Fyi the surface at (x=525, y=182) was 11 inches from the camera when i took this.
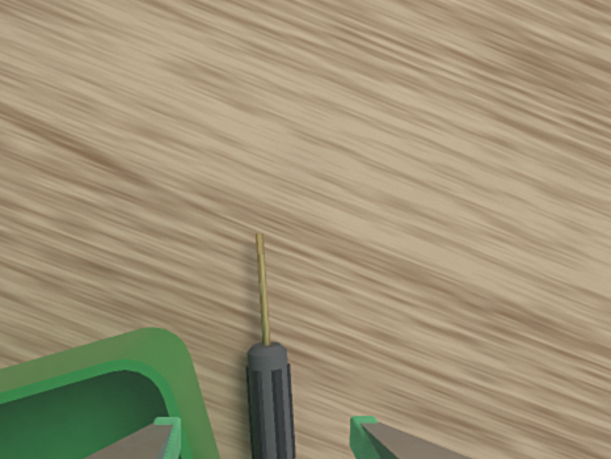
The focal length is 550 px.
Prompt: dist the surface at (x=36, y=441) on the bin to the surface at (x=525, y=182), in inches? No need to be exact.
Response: ~11 inches

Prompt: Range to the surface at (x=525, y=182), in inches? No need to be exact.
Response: 11 inches

